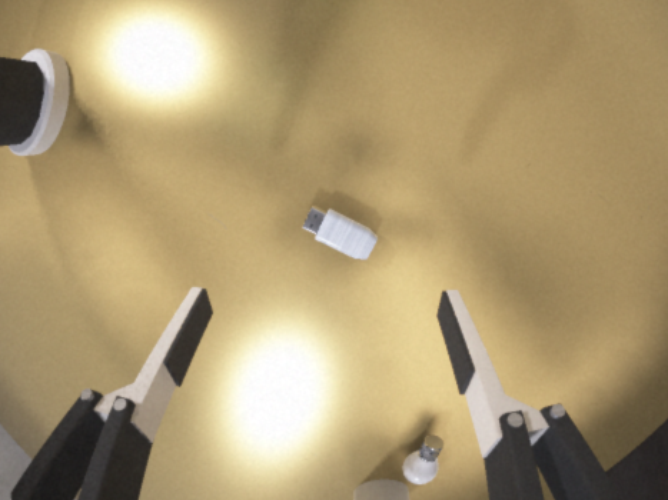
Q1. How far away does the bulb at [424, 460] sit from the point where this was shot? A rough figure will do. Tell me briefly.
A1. The bulb at [424, 460] is at a depth of 0.21 m.

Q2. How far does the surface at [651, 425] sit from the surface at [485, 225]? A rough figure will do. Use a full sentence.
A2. Between the surface at [485, 225] and the surface at [651, 425], the distance is 0.41 m.

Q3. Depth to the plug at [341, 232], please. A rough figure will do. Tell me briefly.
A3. The plug at [341, 232] is at a depth of 0.17 m.

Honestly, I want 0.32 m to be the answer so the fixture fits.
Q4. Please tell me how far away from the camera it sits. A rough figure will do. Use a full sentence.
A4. The z-distance from the camera to the plug at [341, 232] is 0.17 m.

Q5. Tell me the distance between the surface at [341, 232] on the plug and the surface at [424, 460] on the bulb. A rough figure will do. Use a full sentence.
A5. In the real scene, the surface at [341, 232] on the plug and the surface at [424, 460] on the bulb are separated by 0.19 m, point to point.

